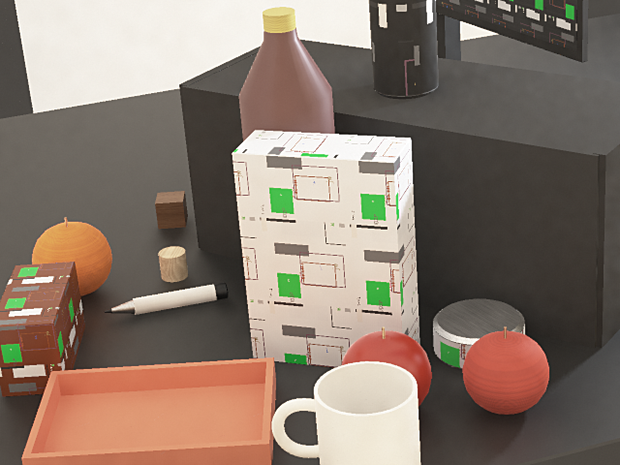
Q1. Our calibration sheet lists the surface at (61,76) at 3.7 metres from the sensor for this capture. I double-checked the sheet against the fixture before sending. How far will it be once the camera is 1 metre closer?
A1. That comes to 2.7 metres.

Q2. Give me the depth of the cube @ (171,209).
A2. Depth: 1.556 metres.

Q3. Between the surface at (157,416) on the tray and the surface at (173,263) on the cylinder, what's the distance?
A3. 0.268 metres

